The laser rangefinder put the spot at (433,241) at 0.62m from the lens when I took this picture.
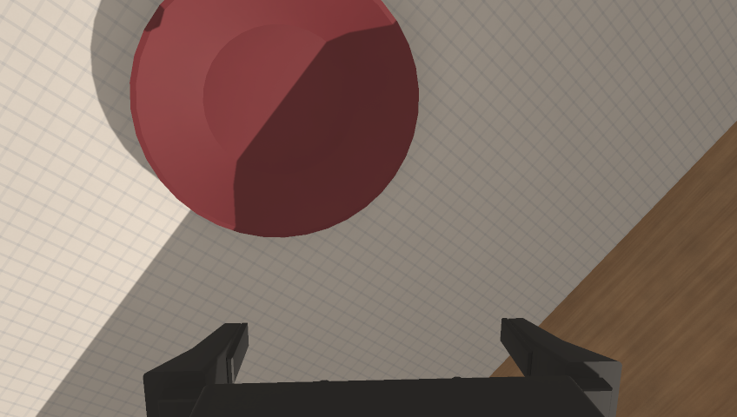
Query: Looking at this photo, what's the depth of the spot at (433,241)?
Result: Depth: 0.62m.
